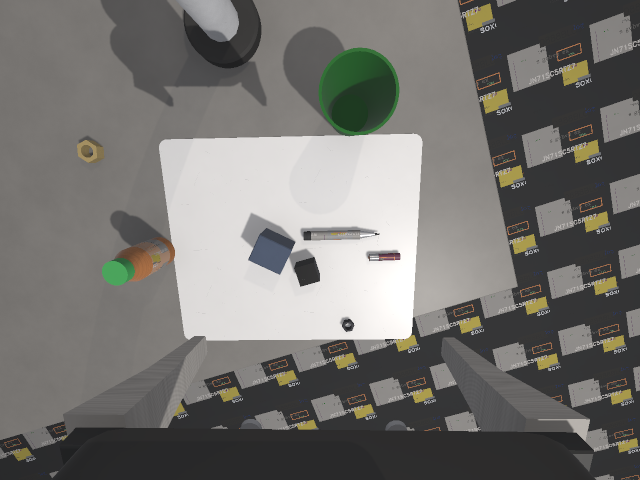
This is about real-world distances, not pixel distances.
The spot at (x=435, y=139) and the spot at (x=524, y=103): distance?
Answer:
0.936 meters
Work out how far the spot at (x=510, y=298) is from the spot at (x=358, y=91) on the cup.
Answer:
1.2 meters
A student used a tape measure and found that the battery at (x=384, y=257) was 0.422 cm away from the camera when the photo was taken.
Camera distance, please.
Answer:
That 0.422 cm doesn't fit this picture. I'd estimate 0.422 meters.
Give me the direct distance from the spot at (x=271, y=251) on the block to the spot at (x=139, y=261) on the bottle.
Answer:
0.16 meters
